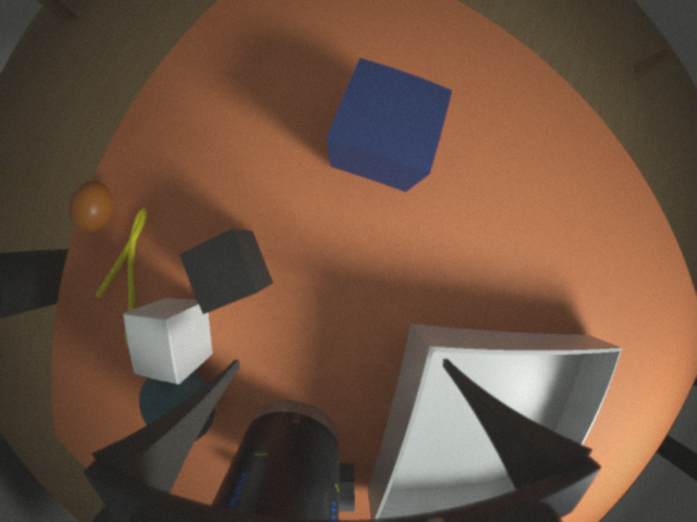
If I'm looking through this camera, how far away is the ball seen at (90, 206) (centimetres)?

Its depth is about 13.7 centimeters.

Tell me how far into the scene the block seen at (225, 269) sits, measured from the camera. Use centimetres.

Depth: 13.9 centimeters.

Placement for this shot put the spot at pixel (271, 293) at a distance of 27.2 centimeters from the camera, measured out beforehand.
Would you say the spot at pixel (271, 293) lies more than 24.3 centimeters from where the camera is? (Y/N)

Y

